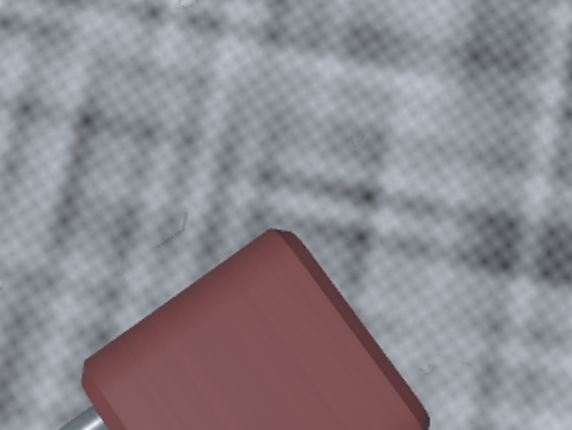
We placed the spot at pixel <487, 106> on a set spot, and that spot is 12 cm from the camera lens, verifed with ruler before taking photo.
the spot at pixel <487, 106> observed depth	12 cm
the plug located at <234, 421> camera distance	10 cm
